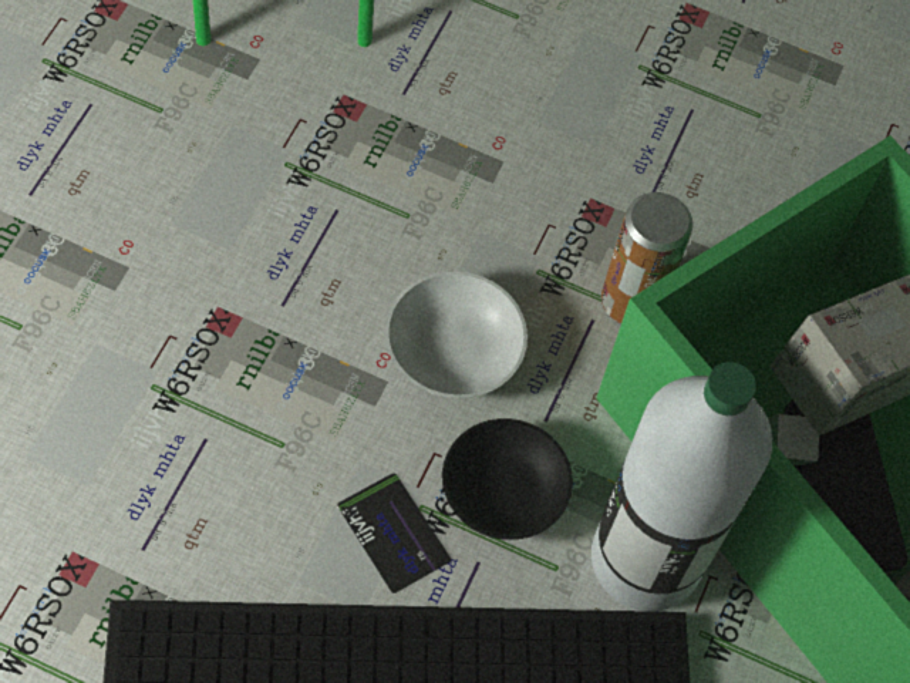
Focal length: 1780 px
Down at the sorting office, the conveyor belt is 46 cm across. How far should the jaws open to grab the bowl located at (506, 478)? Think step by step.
Depth ≈ 138.4 cm
Edge pixels: (442, 479), (572, 479)
Apparent span = 572 − 442 = 130 px
True span = depth × apparent span ÷ focal length = 138.4 × 130 ÷ 1780 = 10.1 cm
